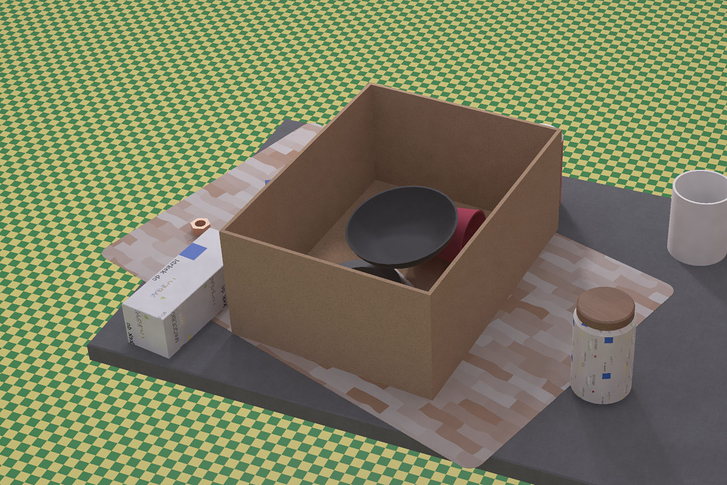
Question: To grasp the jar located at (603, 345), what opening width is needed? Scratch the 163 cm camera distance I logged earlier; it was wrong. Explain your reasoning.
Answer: Distance ≈ 187.1 cm
Endpoints: (572, 344), (633, 347)
Apparent span = √((633 − 572)² + (347 − 344)²) = 61 px
Focal length ≈ 1540 px
Actual span = distance × apparent span / focal length = 187.1 × 61 / 1540 = 7.4 cm
